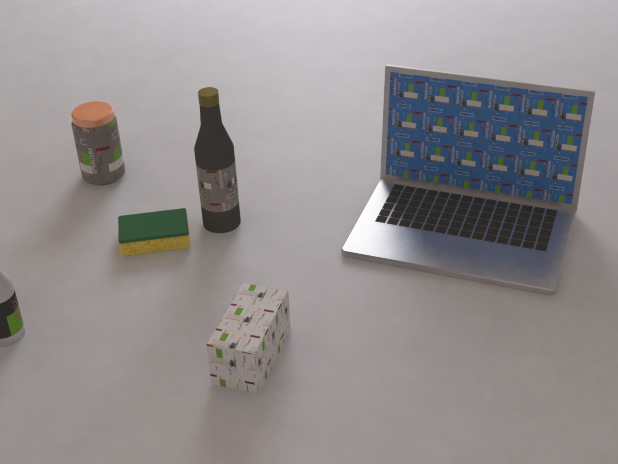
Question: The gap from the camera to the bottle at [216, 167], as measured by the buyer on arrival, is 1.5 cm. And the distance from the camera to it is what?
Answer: 1.5 cm can't be right. It looks like about 1.47 m.

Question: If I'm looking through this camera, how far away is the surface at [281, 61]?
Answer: 2.04 m

